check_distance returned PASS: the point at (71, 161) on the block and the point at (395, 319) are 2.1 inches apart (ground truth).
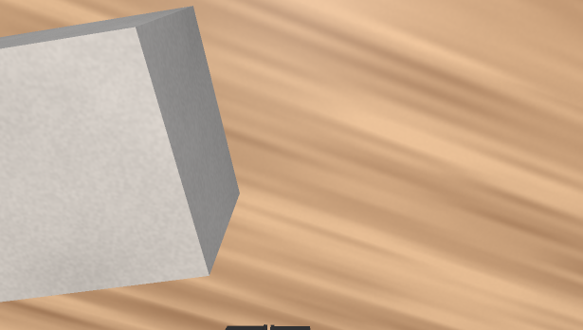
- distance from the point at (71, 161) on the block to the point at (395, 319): 2.1 inches.
